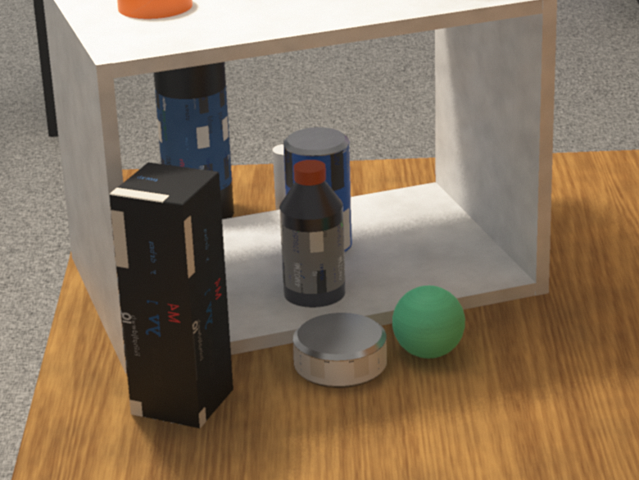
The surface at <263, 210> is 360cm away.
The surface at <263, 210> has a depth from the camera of 360cm.
